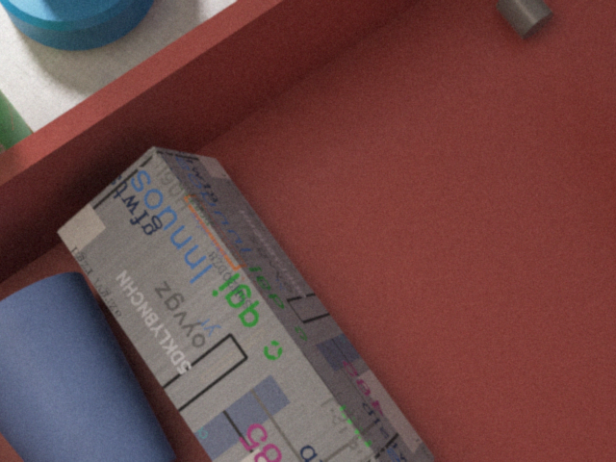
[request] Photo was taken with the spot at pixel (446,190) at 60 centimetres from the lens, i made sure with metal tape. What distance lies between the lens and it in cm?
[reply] 60 centimetres
